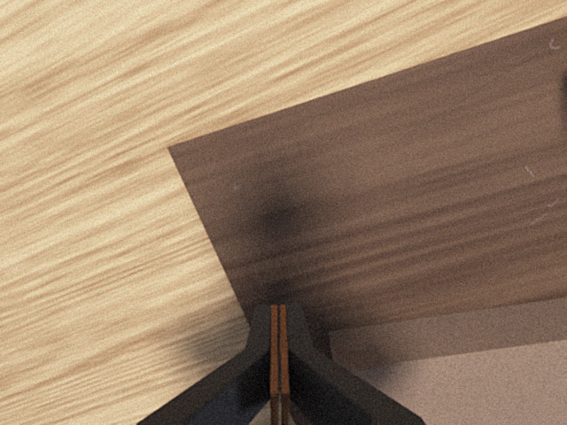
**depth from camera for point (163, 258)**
5.3 in

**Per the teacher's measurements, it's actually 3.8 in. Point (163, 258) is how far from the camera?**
3.8 in

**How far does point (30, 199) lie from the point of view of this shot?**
3.5 in

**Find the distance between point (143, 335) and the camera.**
4.2 in

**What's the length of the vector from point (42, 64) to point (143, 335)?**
3 in

